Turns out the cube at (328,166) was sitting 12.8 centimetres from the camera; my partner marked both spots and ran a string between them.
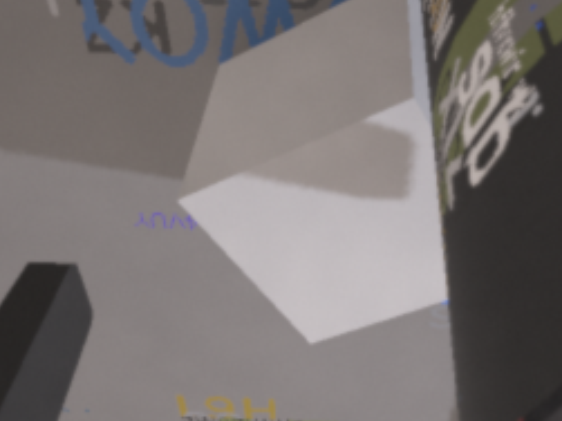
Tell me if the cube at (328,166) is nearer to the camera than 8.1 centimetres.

no

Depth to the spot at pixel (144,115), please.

It's 18.7 centimetres away.

